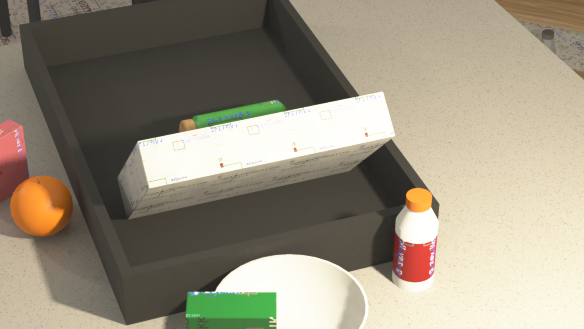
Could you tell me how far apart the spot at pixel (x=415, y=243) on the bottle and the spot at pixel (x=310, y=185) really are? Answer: 0.25 meters
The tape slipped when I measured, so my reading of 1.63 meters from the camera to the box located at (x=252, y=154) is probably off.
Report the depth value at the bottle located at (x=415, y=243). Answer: 1.61 meters
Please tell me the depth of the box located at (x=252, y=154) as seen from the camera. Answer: 1.61 meters
